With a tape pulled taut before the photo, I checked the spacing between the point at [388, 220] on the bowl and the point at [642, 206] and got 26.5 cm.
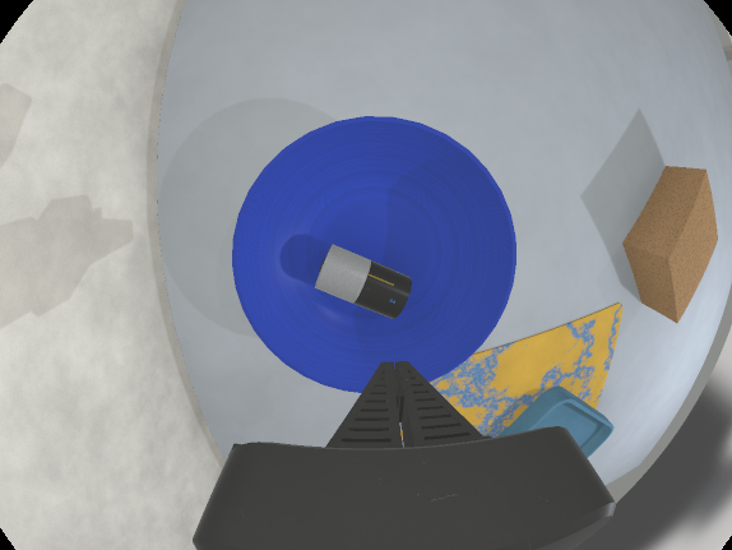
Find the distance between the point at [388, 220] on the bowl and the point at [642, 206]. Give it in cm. 26.5 centimeters
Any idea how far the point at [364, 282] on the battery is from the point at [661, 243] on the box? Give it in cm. roughly 25.8 centimeters
